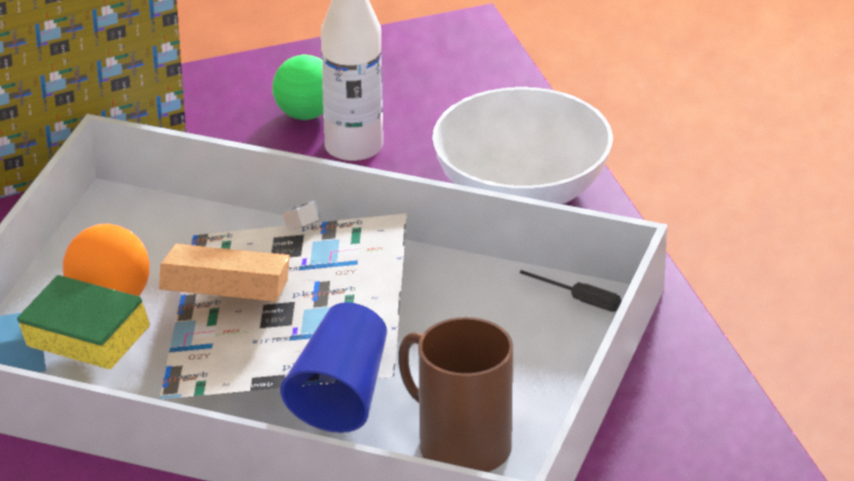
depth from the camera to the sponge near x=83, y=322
262cm
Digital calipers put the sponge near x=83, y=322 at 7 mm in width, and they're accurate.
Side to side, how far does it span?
I think there's been a mix-up: it looks like 7cm, not 7 mm.
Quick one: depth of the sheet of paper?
265cm
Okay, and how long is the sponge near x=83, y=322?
11cm
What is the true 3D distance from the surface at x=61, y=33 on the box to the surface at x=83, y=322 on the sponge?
37cm
